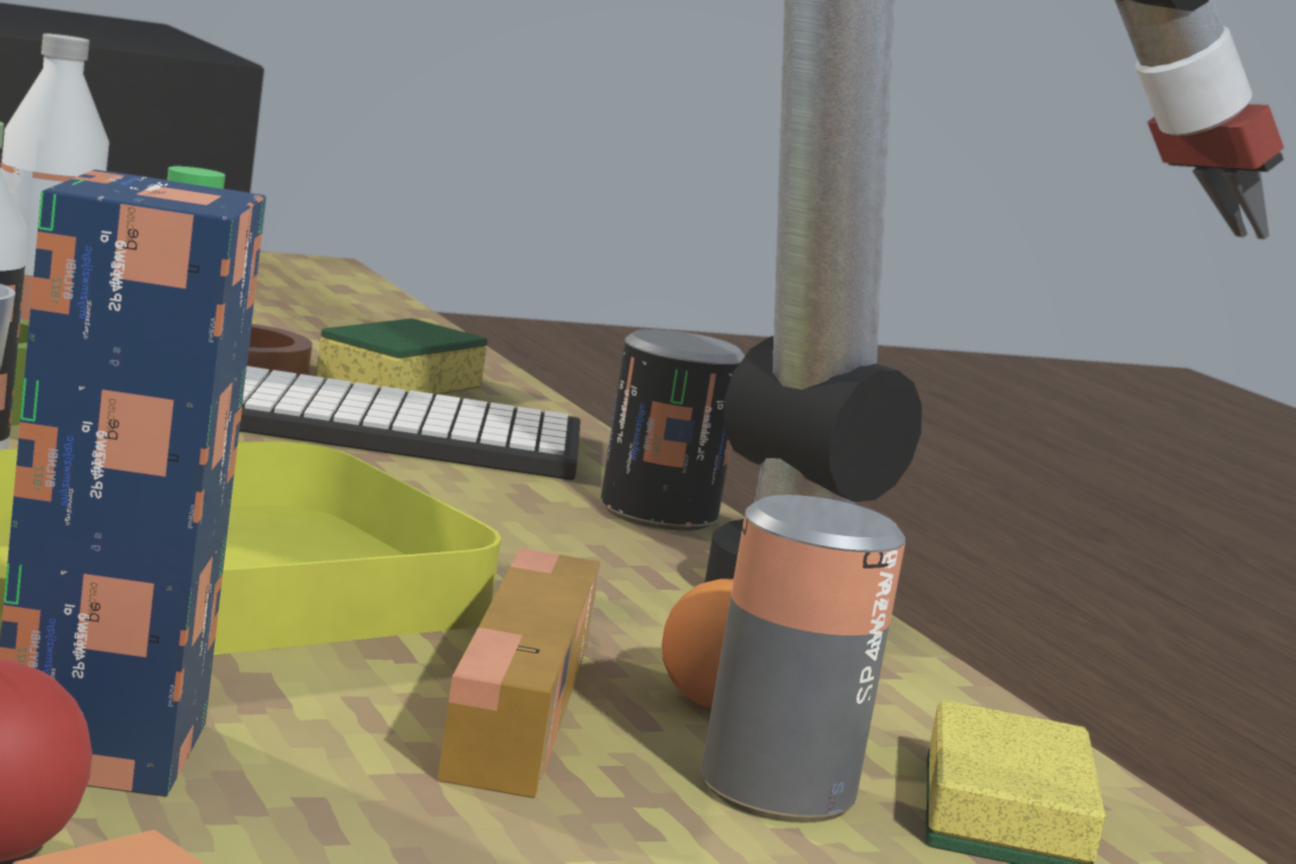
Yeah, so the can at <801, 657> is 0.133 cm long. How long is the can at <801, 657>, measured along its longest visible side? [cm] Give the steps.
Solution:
0.133 cm can't be right, so I'll go by the picture.
Depth ≈ 84.7 cm
Edge pixels: (774, 819), (830, 499)
Size in pixels = √((830 - 774)² + (819 - 499)²) = 325 px
Focal length ≈ 2070 px
True size = depth × size in pixels / focal length = 84.7 × 325 / 2070 = 13.3 cm
